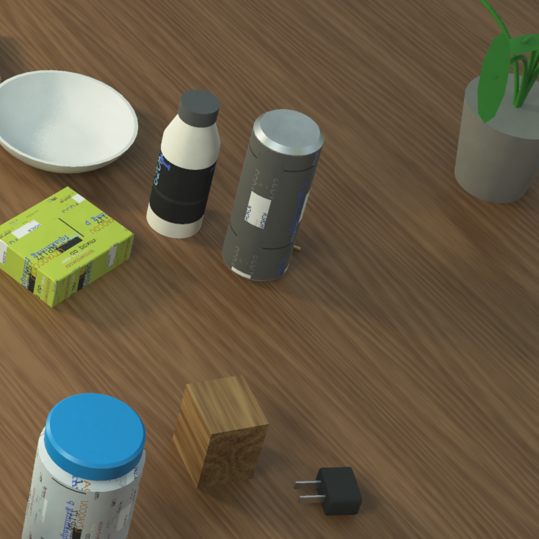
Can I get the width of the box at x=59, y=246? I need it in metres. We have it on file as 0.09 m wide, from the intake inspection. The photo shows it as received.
0.09

